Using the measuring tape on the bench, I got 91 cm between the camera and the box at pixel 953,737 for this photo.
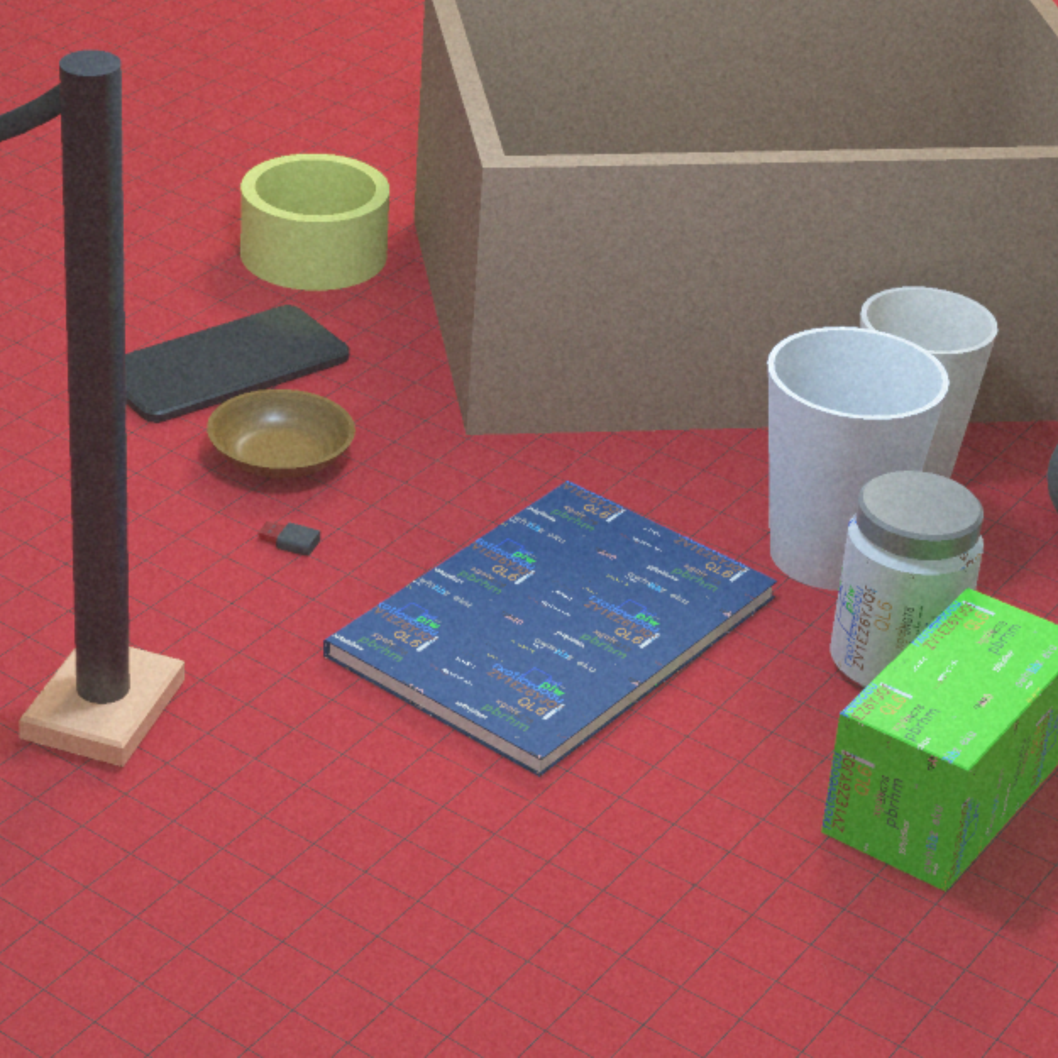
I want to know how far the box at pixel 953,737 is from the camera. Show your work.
Depth ≈ 91.0 cm (your figure)
Answer: 91.0 cm
